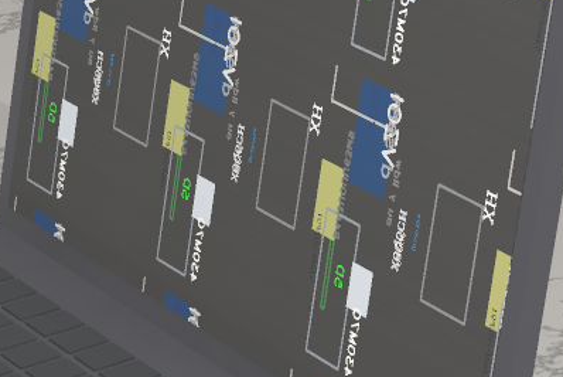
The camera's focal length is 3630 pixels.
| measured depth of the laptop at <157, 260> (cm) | 128 |
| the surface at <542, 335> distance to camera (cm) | 127.4 |
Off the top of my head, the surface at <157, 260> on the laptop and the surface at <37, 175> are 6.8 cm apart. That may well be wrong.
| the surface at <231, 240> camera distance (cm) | 123.6 |
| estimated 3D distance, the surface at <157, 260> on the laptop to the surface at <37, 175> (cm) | 9.6 |
